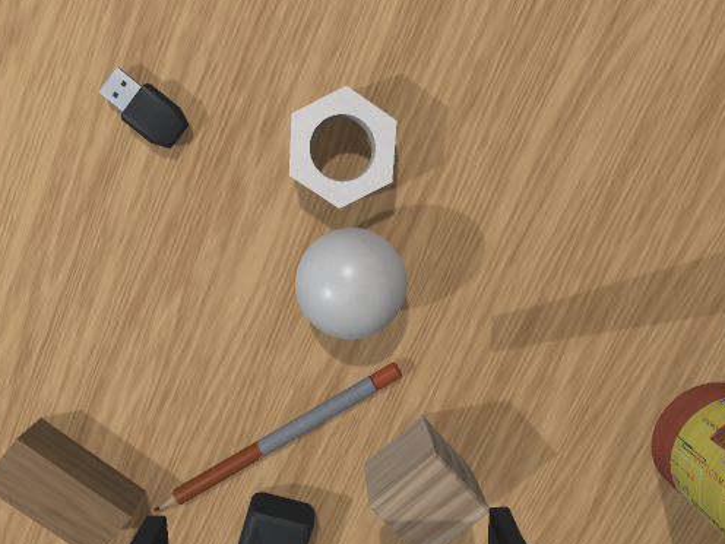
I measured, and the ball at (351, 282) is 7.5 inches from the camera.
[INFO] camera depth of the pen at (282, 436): 9.4 inches
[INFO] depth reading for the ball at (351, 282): 7.5 inches
